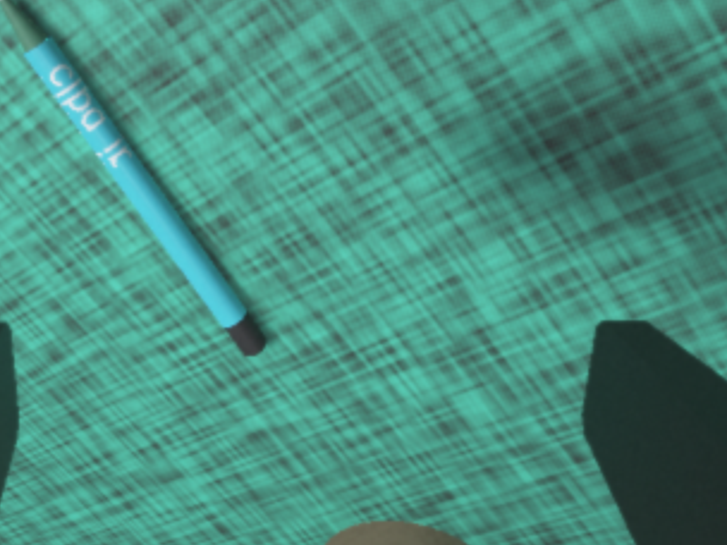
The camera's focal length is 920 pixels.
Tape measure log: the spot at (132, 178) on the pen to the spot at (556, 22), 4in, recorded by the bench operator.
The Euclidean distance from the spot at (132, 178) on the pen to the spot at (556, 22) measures 4in.
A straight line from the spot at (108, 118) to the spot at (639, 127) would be 4.6in long.
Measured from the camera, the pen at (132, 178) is 8.4in away.
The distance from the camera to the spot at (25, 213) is 9.3in.
